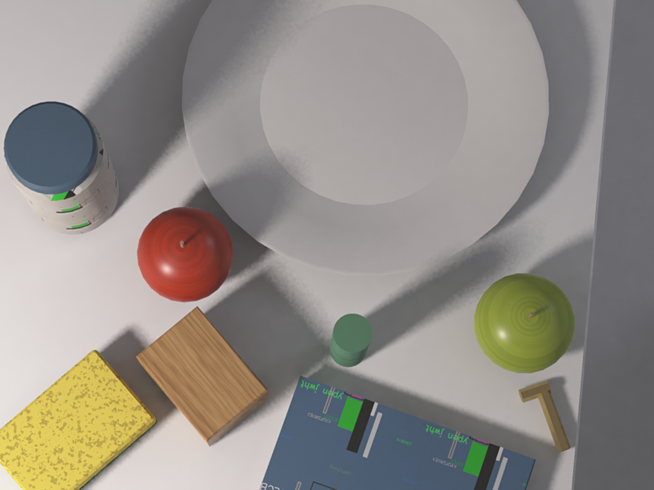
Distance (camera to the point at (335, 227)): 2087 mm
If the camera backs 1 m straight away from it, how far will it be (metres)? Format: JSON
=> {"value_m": 3.087}
